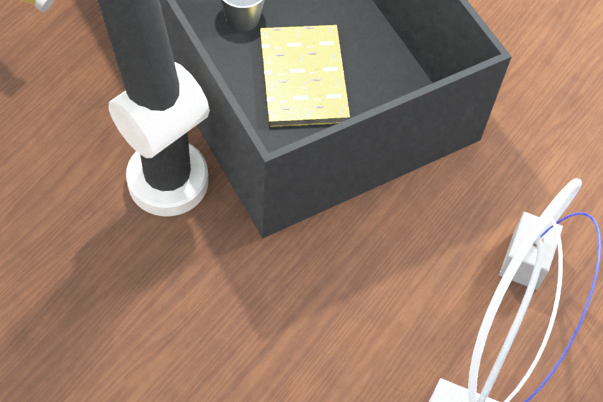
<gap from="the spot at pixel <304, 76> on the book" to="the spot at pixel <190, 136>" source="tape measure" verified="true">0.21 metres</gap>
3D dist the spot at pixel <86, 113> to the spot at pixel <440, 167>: 0.57 metres
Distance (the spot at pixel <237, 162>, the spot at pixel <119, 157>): 0.22 metres
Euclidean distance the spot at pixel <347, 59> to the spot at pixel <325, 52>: 0.04 metres
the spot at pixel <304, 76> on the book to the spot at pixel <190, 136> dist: 0.21 metres
